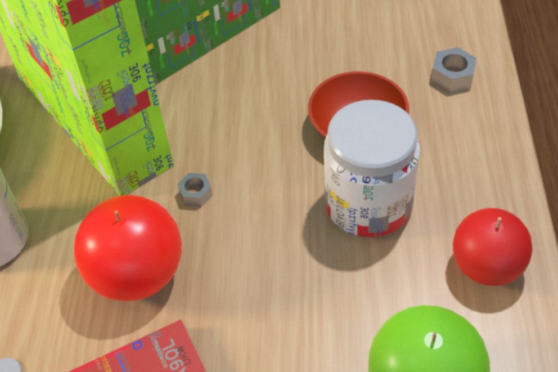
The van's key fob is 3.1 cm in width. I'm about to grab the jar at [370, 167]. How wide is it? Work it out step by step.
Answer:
Depth ≈ 65.1 cm
Edges: (324, 168), (417, 168)
Size in pixels = 417 − 324 = 93 px
Focal length ≈ 840 px
Actual size = depth × size in pixels / focal length = 65.1 × 93 / 840 = 7.2 cm
